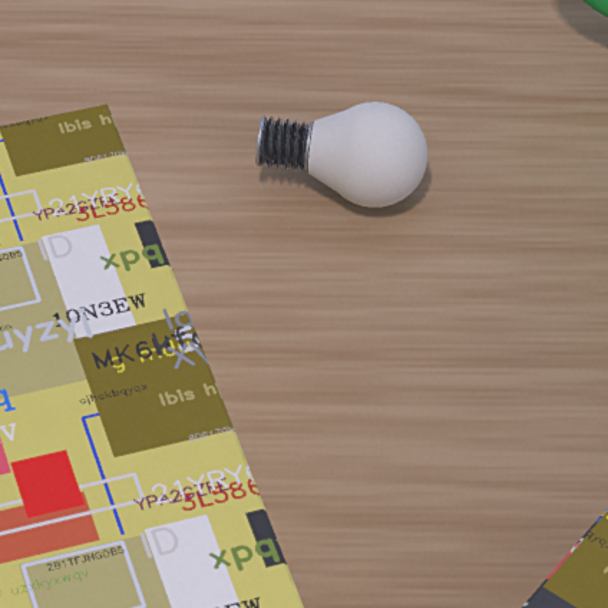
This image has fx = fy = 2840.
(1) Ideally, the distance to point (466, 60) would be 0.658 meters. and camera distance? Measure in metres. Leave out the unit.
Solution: 0.791
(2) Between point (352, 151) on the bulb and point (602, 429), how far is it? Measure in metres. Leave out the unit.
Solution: 0.097
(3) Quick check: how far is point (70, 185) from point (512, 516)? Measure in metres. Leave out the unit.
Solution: 0.139
